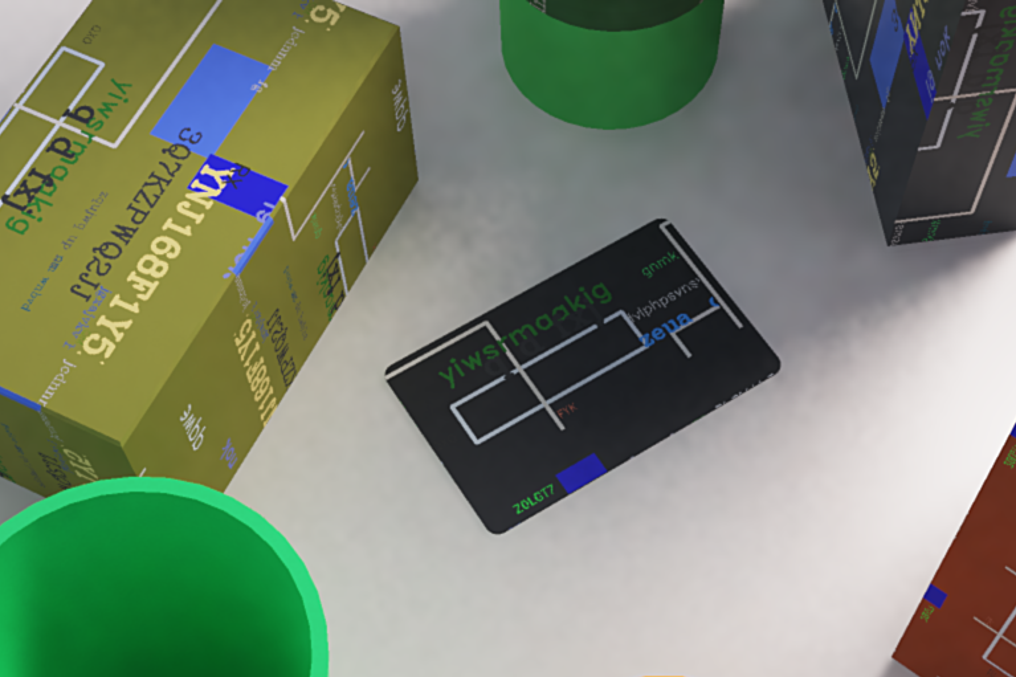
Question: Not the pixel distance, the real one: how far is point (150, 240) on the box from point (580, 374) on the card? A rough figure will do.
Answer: 0.11 m

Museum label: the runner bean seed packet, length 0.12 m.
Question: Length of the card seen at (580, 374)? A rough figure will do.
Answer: 0.09 m

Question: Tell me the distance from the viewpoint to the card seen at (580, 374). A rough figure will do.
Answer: 0.43 m

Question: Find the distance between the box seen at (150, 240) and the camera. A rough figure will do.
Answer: 0.38 m

